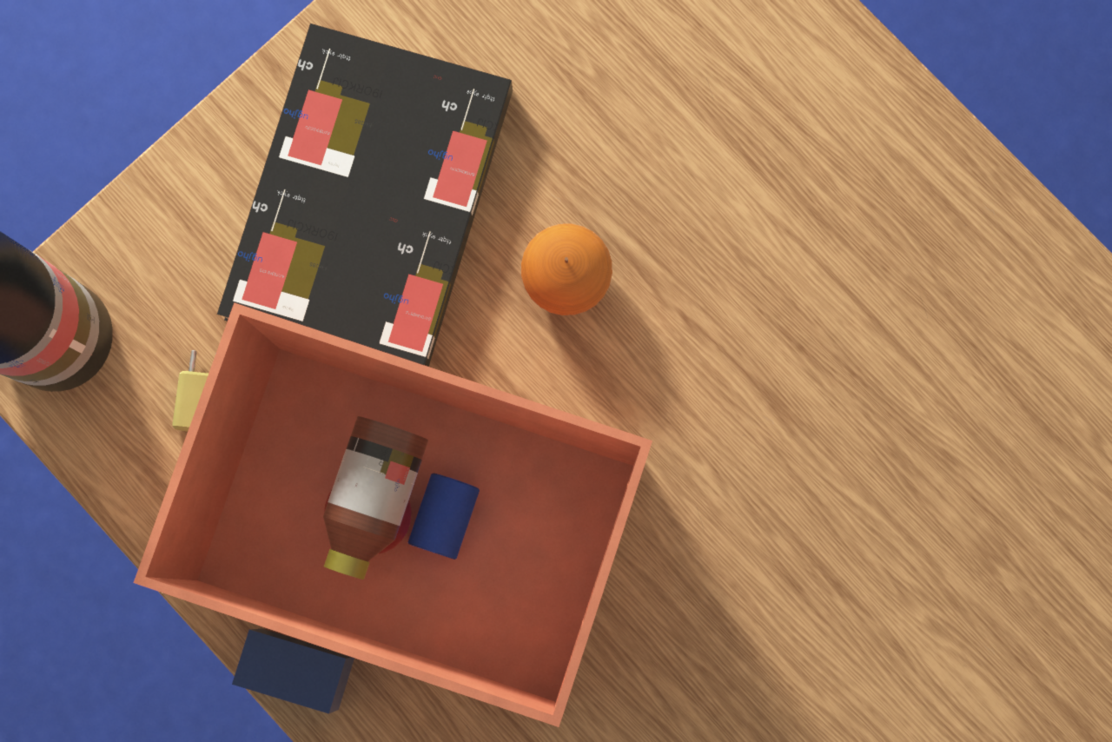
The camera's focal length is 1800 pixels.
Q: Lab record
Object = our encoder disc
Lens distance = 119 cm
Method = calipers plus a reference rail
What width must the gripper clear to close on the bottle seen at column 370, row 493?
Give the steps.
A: Distance: about 126.9 cm
Endpoints: (333, 488), (404, 512)
Span in pixels = sqrt((404 - 333)^2 + (512 - 488)^2) = 75 px
True span = distance * span in pixels / focal length = 126.9 * 75 / 1800 = 5.3 cm
